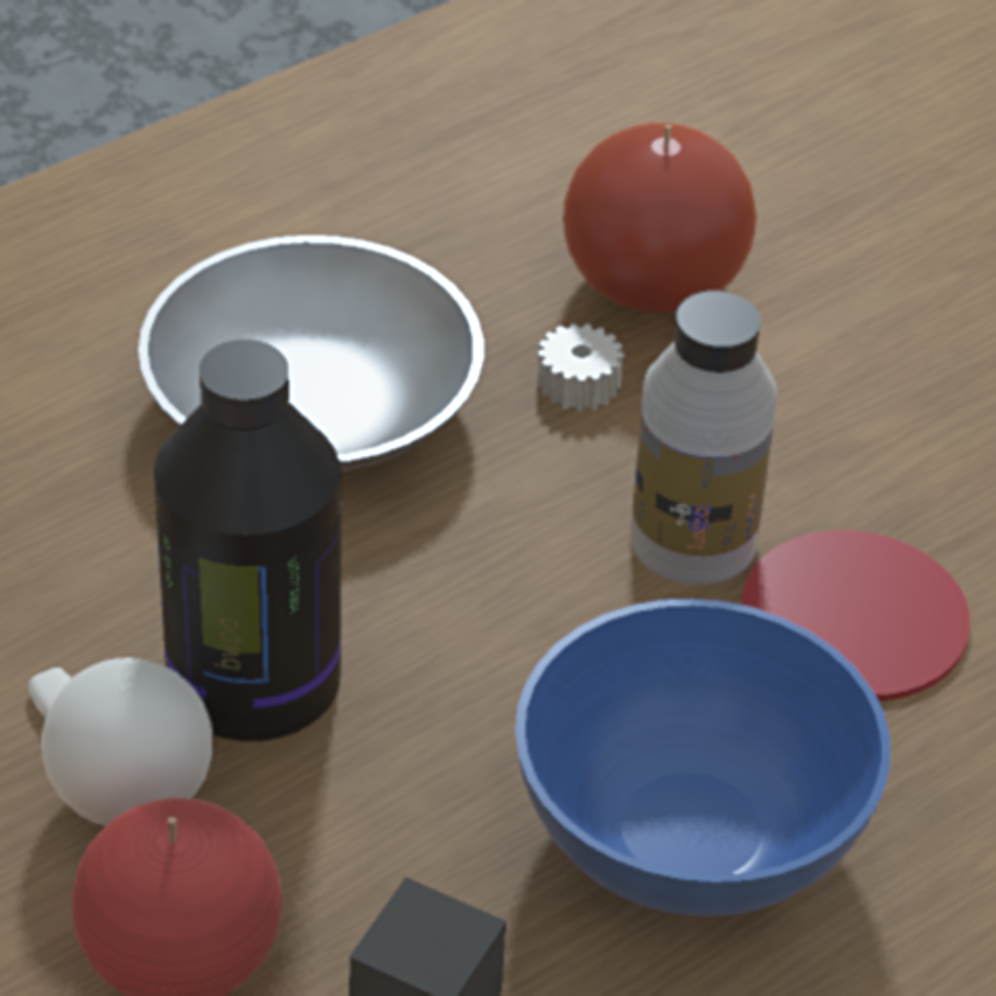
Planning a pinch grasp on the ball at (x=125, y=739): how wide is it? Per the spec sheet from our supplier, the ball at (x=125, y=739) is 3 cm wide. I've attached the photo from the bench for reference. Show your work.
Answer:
Physical size = 3.0 cm (from the question)
There's nothing to calculate: the width is 3.0 cm.
